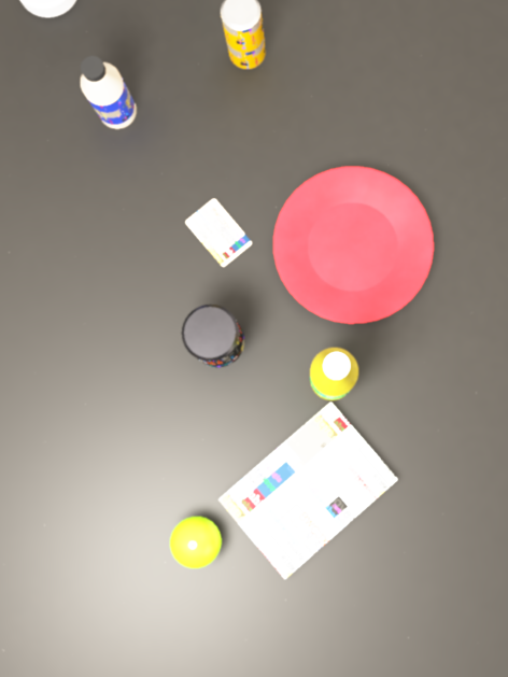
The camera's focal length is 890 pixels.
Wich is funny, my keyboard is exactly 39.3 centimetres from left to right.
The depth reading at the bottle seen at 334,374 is 101.8 centimetres.
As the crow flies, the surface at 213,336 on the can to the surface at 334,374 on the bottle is 20.2 centimetres.
